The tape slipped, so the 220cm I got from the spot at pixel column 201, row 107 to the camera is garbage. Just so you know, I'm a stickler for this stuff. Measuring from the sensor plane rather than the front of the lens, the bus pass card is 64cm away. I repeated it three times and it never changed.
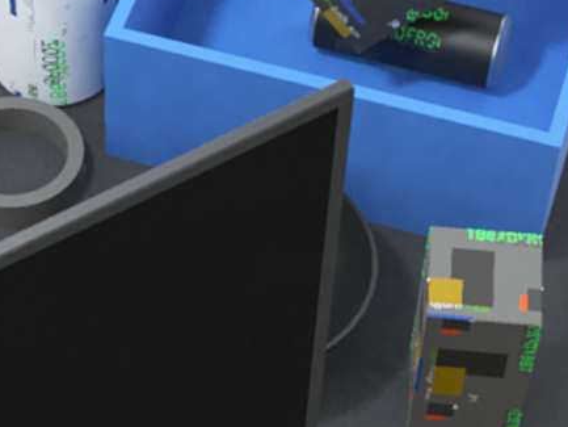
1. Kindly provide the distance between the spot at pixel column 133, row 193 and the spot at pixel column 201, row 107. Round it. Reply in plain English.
roughly 50cm
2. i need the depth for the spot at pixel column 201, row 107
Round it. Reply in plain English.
That's 158cm.
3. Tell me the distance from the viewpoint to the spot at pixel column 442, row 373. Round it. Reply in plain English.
Approximately 147cm.
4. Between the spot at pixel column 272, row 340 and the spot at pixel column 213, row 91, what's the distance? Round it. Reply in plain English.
Just about 35cm.
